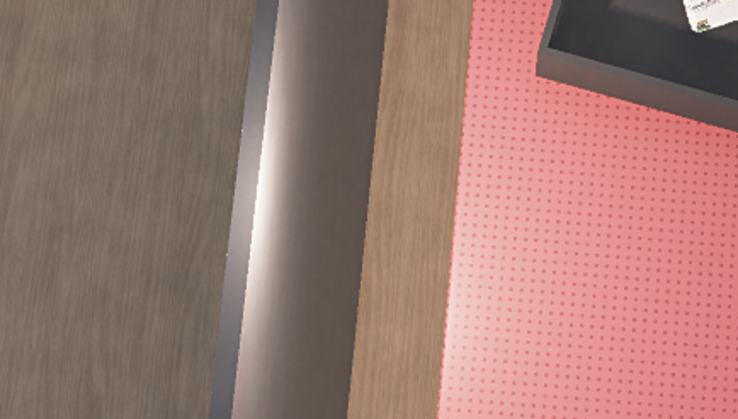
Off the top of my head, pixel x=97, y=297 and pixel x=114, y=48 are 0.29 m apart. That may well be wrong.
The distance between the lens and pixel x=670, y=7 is 1.88 m.
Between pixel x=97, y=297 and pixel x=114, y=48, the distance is 0.4 m.
